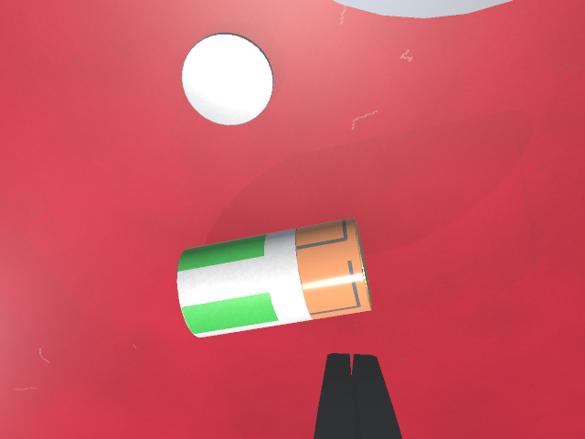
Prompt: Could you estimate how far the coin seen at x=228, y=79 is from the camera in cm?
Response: It's 13.6 centimeters away.

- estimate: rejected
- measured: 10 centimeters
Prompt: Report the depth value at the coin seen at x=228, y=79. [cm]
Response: The depth is 10 centimeters.

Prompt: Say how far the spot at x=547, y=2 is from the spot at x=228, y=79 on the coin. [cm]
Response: 5.7 centimeters

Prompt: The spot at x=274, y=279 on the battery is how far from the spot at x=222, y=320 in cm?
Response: 1.4 centimeters

